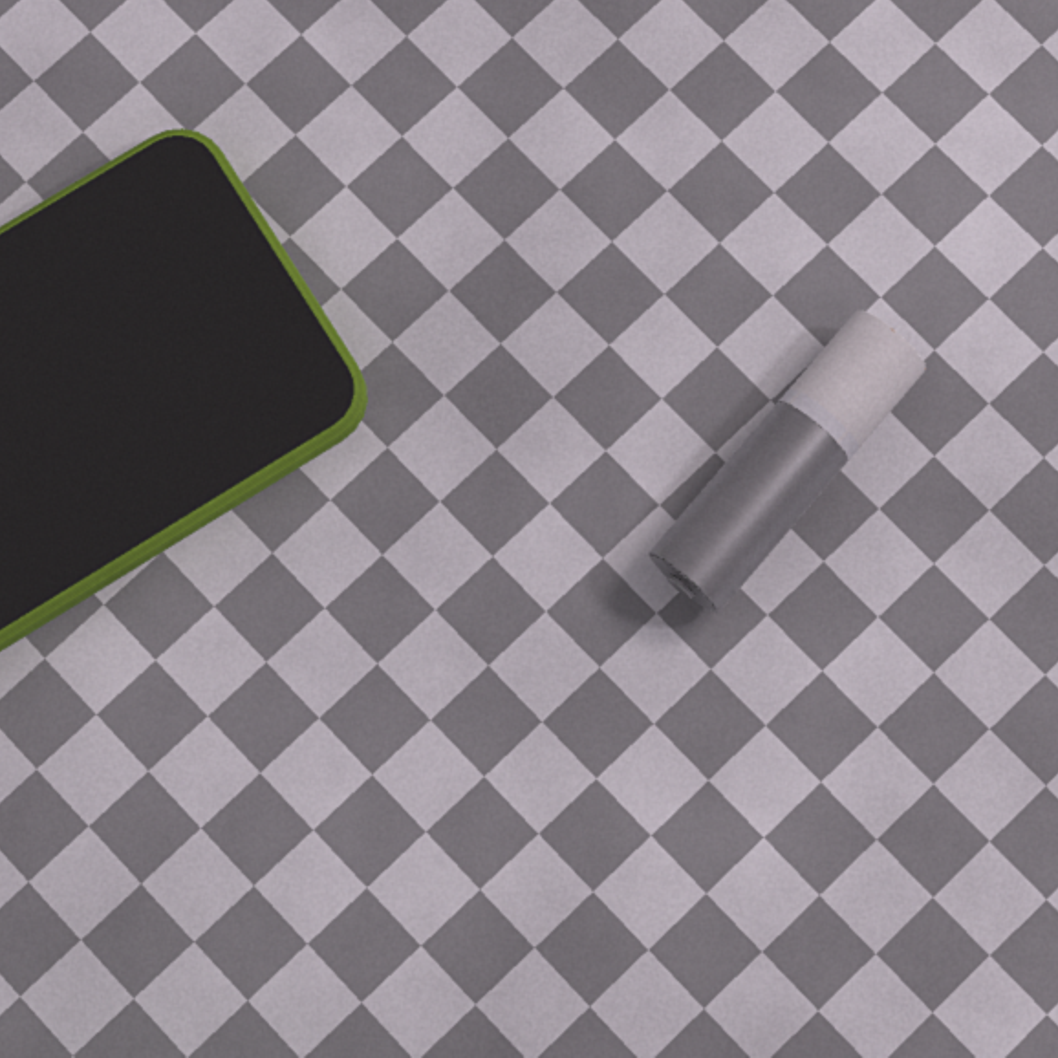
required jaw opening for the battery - 0.7 inches.
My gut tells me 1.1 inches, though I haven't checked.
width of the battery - 0.7 inches.
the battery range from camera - 29.1 inches.
